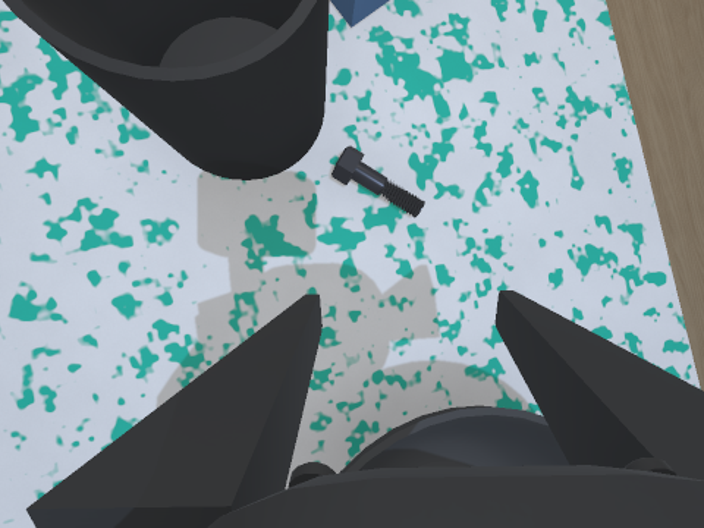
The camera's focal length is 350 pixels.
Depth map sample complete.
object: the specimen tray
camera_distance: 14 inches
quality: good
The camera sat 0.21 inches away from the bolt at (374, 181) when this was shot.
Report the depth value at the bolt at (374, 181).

Roughly 6.5 inches. The 0.21 inches figure must have the wrong number or unit.

